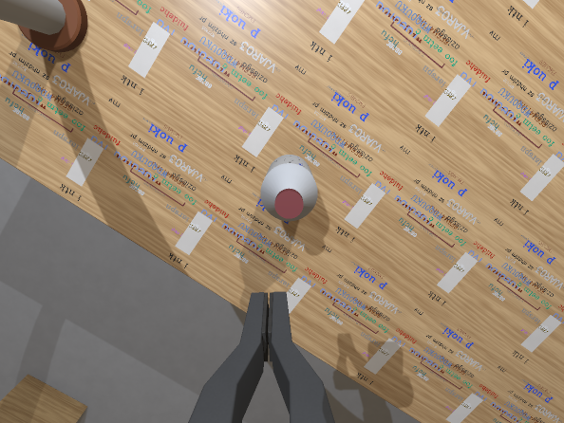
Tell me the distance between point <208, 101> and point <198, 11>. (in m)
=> 0.12 metres.
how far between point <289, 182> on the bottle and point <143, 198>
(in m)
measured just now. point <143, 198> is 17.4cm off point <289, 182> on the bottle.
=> 0.174 metres.
